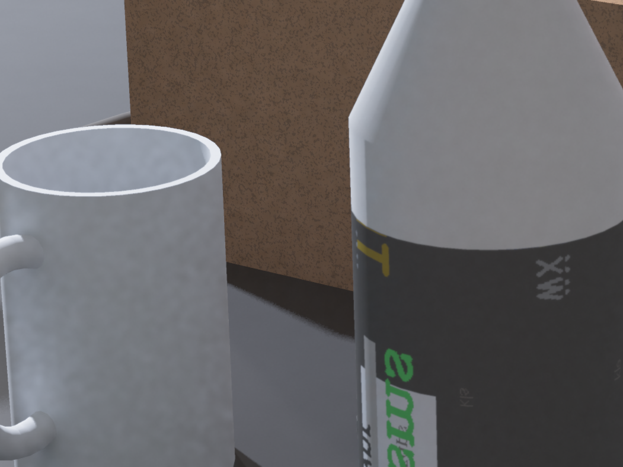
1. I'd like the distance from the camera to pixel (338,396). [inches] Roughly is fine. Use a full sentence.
The distance from the camera to pixel (338,396) is 36 inches.
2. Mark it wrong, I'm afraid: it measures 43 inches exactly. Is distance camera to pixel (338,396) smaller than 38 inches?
no
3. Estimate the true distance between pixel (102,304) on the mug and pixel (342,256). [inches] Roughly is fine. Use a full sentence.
In the real scene, pixel (102,304) on the mug and pixel (342,256) are separated by 9 inches, point to point.
